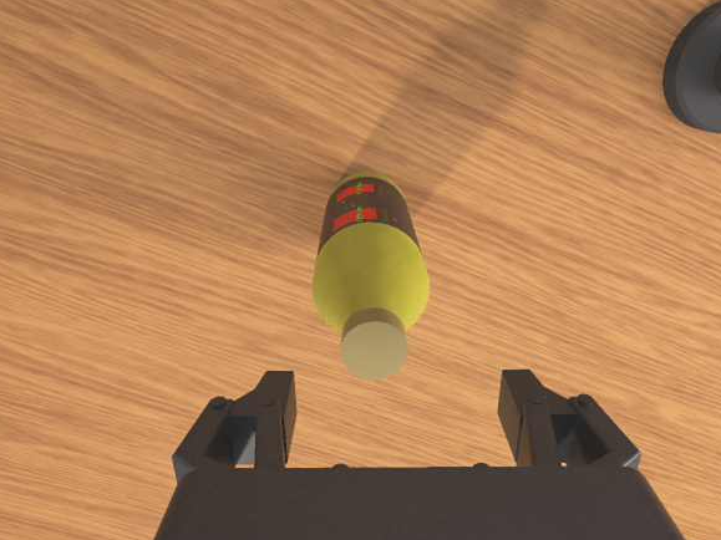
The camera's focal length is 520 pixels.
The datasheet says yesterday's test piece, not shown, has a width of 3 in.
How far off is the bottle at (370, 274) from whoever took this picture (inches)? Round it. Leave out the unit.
10
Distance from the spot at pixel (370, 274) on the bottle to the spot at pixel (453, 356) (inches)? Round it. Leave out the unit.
10
